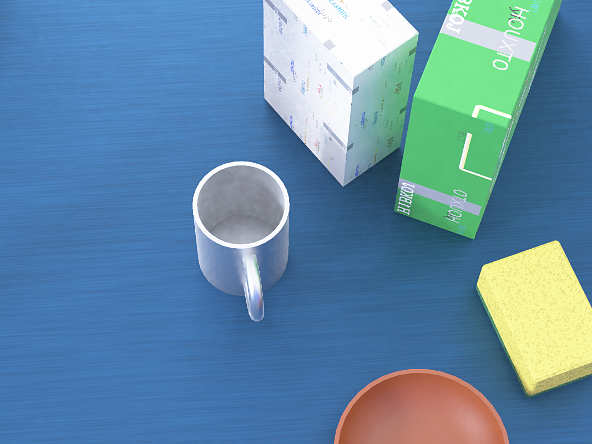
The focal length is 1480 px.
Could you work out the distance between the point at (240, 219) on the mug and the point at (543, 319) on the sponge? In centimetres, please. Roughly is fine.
approximately 24 cm
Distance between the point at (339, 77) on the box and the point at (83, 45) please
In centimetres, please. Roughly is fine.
approximately 27 cm
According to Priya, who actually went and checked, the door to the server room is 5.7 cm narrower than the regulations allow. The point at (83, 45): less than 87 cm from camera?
nope
